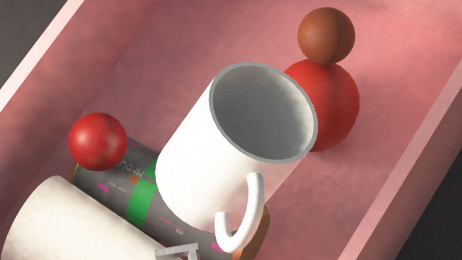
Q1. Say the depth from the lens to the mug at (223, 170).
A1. The depth is 43.4 inches.

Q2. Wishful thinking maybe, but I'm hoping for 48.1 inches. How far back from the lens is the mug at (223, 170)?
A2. Maybe 43.4 inches.

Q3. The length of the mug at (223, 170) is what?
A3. Around 4.6 inches long.

